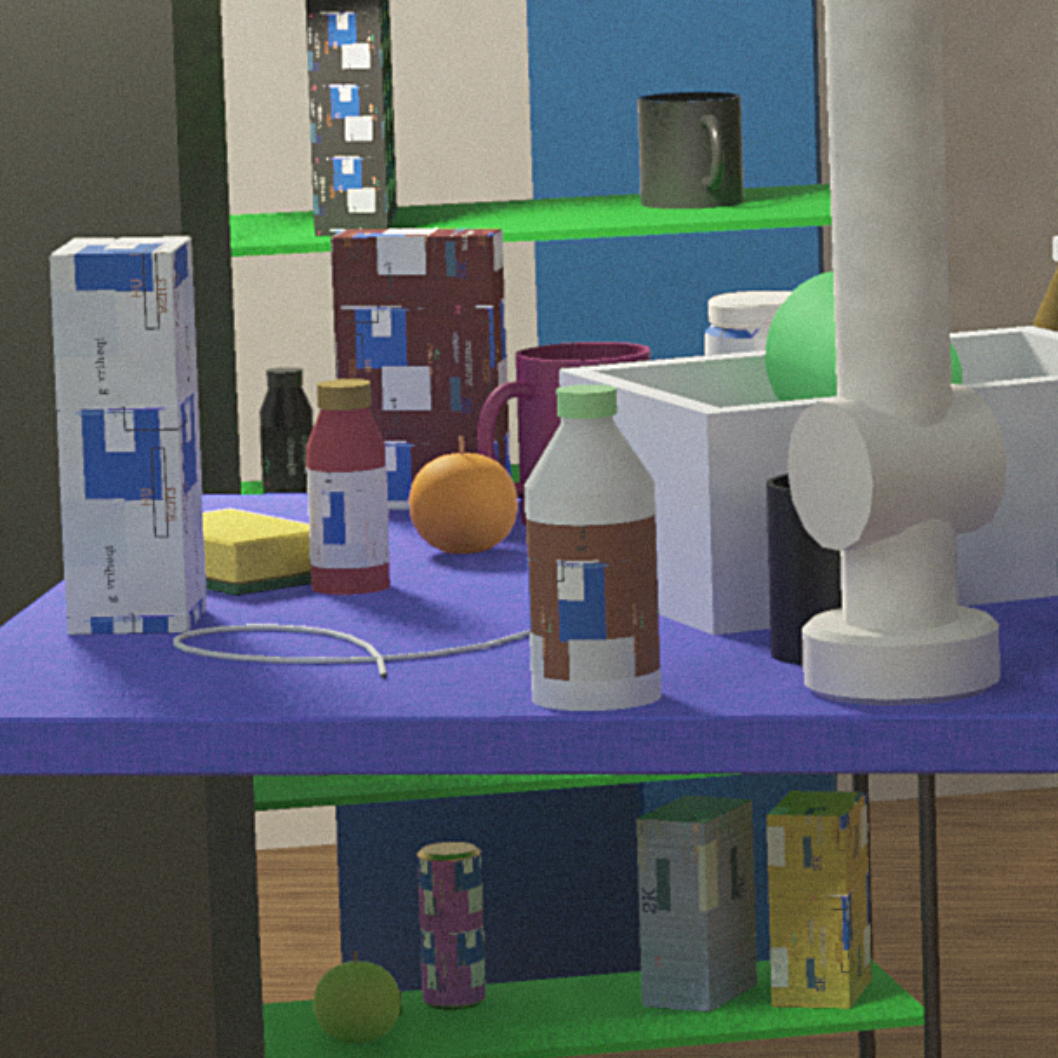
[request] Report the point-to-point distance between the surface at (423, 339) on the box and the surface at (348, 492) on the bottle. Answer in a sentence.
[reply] The direct distance between the surface at (423, 339) on the box and the surface at (348, 492) on the bottle works out to 29 cm.
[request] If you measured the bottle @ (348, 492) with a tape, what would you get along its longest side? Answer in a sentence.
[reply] The span of the bottle @ (348, 492) along its longest direction is 12 cm.
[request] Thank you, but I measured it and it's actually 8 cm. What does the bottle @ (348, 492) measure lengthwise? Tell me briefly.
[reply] Along its longest axis, the bottle @ (348, 492) measures 8 cm.
